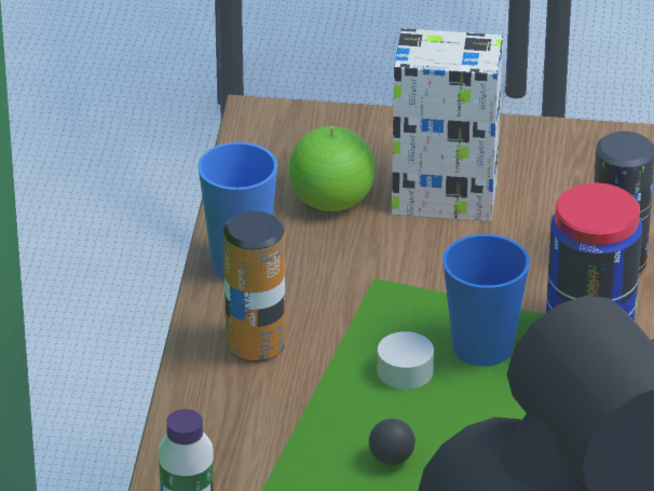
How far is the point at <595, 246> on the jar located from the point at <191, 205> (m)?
Approximately 1.38 m.
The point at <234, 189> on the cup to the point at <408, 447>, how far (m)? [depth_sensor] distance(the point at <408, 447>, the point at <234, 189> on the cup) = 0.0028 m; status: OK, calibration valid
About 0.3 m, going by the photo. Is 0.0028 m a typo?
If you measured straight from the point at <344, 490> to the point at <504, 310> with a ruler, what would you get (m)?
Approximately 0.22 m.
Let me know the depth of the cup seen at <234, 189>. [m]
Approximately 2.92 m.
